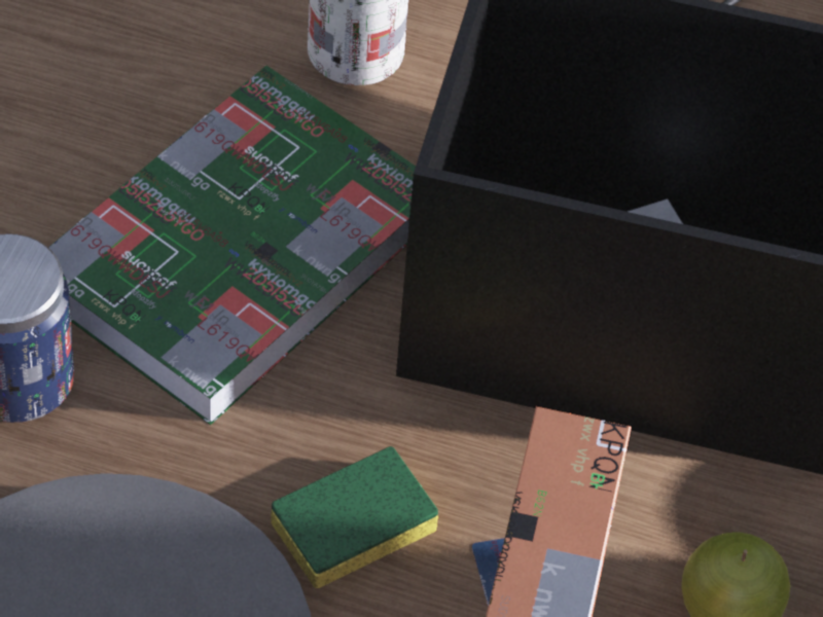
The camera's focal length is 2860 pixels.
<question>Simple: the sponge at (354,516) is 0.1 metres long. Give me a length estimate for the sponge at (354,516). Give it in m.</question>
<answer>0.1</answer>
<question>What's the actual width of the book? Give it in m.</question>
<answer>0.18</answer>
